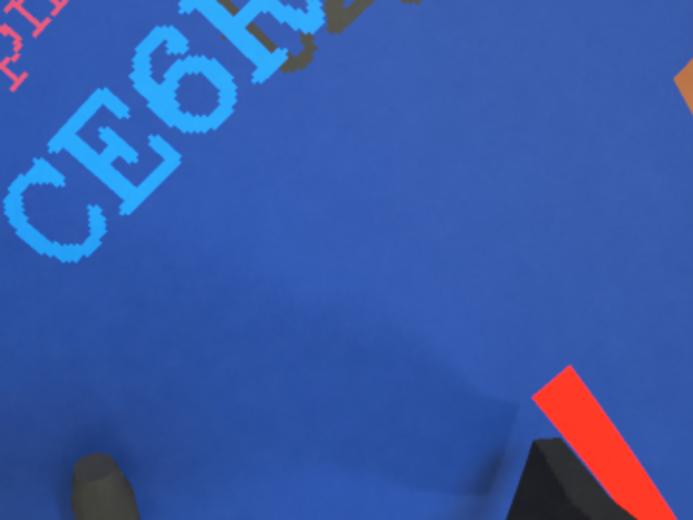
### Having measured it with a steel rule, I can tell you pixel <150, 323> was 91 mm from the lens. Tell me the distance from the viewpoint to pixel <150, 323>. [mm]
91 mm

